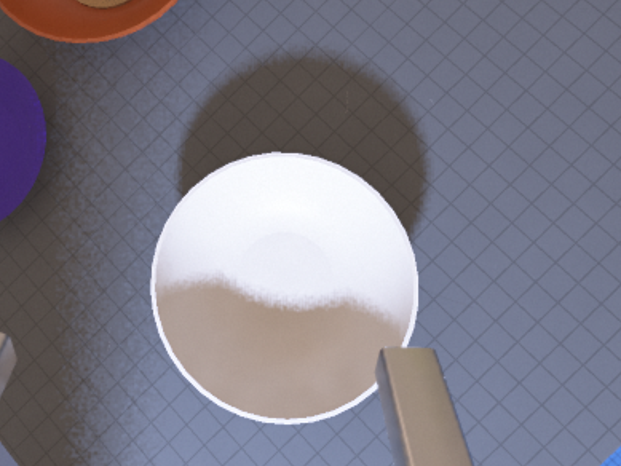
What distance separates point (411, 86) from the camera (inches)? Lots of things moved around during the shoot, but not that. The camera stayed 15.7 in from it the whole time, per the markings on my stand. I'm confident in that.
15.7 in
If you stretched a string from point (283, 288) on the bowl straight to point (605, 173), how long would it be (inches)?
Approximately 9.2 in
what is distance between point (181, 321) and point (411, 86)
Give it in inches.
Approximately 9.2 in
